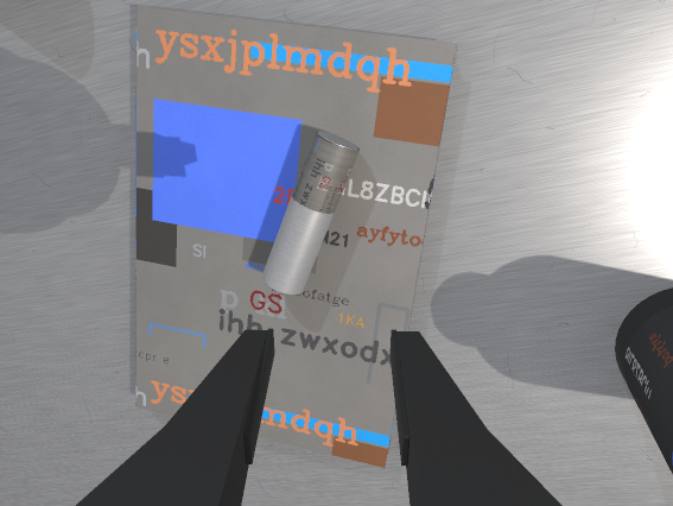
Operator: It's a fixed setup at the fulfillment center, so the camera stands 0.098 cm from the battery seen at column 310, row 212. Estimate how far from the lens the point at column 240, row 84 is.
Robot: 22.4 cm.
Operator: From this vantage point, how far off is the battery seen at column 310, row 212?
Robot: 0.098 cm can't be right. It looks like about 21.4 cm.
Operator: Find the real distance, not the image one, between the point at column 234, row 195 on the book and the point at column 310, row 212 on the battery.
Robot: 4.3 cm.
